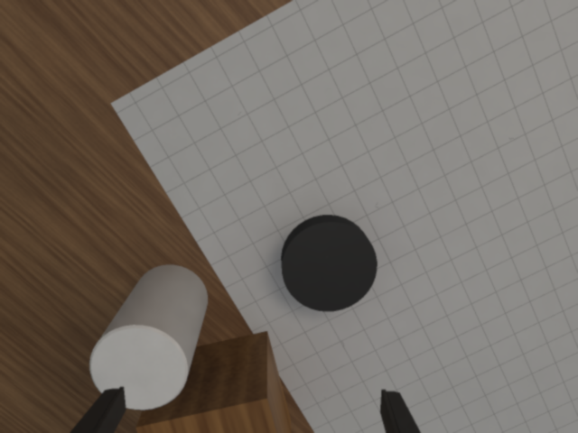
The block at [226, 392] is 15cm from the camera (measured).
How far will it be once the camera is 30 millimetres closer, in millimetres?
120 millimetres
